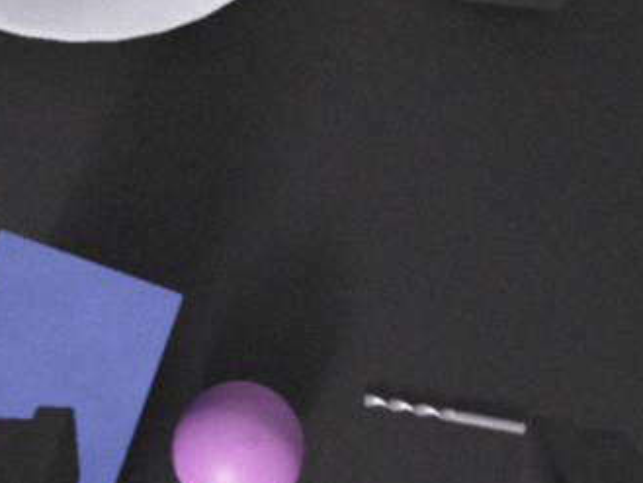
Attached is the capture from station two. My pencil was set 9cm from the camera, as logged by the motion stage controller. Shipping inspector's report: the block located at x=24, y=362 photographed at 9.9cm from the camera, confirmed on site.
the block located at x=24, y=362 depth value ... 9.9cm
